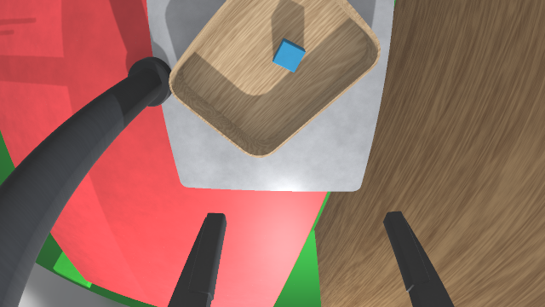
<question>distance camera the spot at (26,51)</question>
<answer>~34.1 cm</answer>
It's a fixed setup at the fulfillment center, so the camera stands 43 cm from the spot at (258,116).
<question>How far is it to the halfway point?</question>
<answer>21.5 cm</answer>
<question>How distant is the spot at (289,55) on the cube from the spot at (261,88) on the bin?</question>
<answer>~8.5 cm</answer>
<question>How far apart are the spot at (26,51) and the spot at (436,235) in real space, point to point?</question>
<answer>~114.7 cm</answer>
